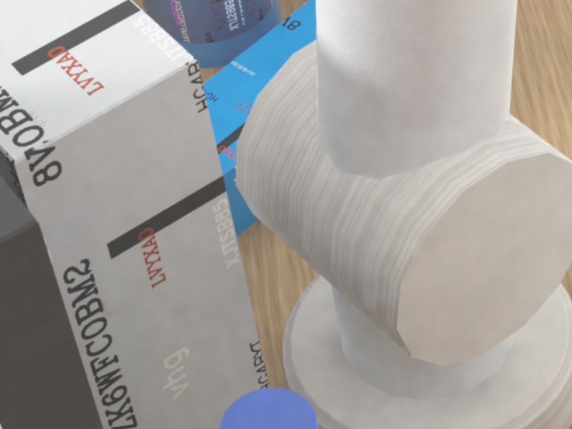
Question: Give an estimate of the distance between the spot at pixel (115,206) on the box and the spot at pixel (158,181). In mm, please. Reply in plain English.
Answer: The segment joining the spot at pixel (115,206) on the box and the spot at pixel (158,181) has a length of 17 mm.

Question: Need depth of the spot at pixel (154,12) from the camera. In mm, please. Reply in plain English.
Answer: The camera sees the spot at pixel (154,12) at a depth of 990 mm.

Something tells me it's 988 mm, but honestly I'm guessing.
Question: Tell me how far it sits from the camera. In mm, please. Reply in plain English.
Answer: The camera sees the spot at pixel (154,12) at a depth of 990 mm.

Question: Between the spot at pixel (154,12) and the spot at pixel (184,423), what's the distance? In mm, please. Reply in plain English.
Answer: The straight-line distance between the spot at pixel (154,12) and the spot at pixel (184,423) is 252 mm.

